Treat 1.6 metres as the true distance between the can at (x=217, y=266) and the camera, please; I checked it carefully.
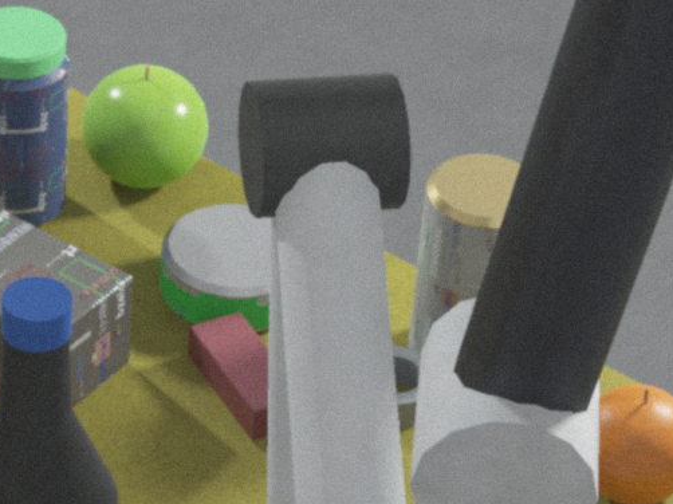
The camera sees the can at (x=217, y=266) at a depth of 1.6 metres.
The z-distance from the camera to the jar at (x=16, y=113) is 1.6 metres.
